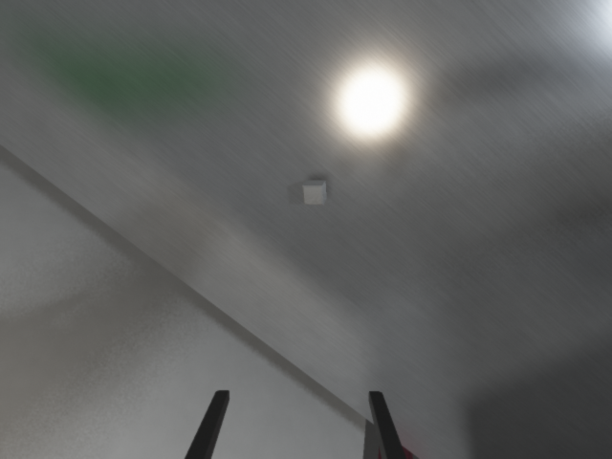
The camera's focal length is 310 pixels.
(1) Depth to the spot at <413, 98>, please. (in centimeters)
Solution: Along the camera's viewing axis, the spot at <413, 98> is 24.9 cm out.
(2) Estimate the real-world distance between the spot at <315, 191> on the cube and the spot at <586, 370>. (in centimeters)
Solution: Between the spot at <315, 191> on the cube and the spot at <586, 370>, the distance is 33.8 cm.
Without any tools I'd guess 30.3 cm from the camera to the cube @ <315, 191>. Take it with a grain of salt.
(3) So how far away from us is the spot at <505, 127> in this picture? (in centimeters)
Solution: The camera sees the spot at <505, 127> at a depth of 24.3 cm.
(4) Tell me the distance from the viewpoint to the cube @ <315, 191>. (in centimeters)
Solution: The depth of the cube @ <315, 191> is 28.6 cm.
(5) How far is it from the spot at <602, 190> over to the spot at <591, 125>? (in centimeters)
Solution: The vector from the spot at <602, 190> to the spot at <591, 125> has a length of 5.5 cm.
